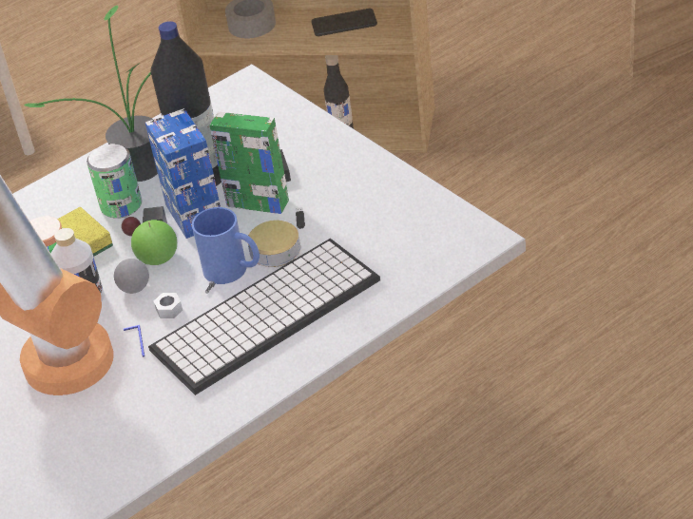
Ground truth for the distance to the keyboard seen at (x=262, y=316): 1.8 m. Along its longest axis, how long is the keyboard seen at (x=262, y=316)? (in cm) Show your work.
Depth: about 180.0 cm (from the question)
Edge pixels: (170, 371), (356, 259)
Span in pixels = sqrt((356 - 170)^2 + (371 - 259)^2) = 217 px
Focal length: about 1440 px
Actual span = depth * span in pixels / focal length = 180.0 * 217 / 1440 = 27.1 cm
